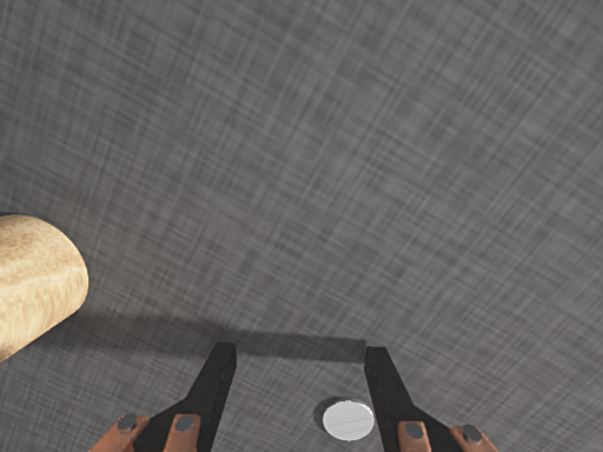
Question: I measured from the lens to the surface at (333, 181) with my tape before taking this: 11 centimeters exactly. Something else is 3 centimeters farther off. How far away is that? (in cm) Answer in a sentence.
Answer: It works out to 14 centimeters.

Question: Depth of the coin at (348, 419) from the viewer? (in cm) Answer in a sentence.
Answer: That's 13.8 centimeters.

